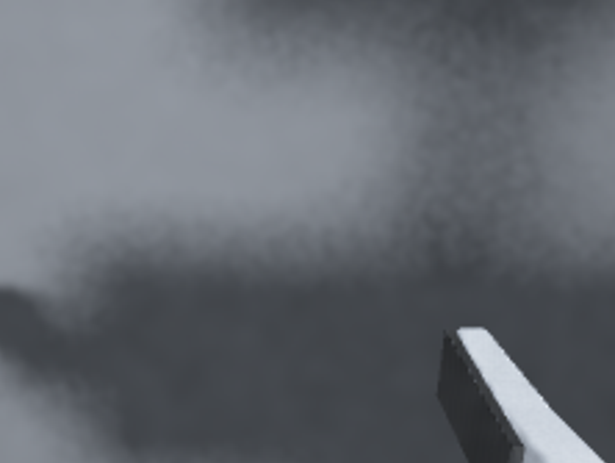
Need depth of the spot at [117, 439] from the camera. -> 16.1 cm
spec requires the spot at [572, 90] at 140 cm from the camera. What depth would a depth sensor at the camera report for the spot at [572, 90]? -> 14.2 cm
